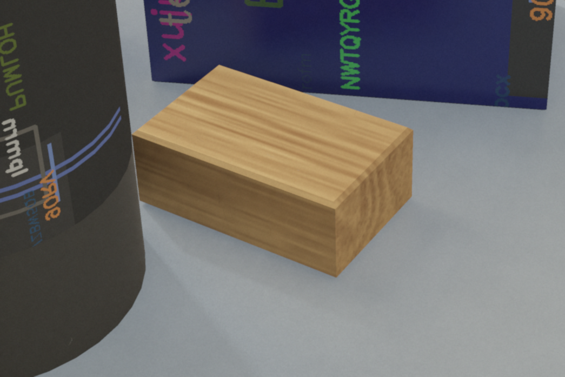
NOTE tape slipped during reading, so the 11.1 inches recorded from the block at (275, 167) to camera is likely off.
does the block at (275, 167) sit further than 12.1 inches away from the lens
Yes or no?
yes
